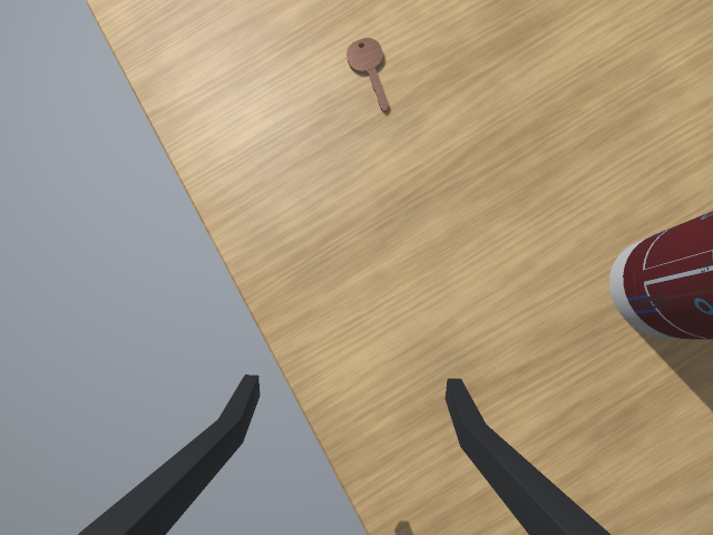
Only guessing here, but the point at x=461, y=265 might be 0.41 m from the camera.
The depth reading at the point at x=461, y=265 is 0.25 m.
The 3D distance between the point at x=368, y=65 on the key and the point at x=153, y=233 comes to 1.196 m.
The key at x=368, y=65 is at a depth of 0.277 m.
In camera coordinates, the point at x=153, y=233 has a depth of 1.277 m.
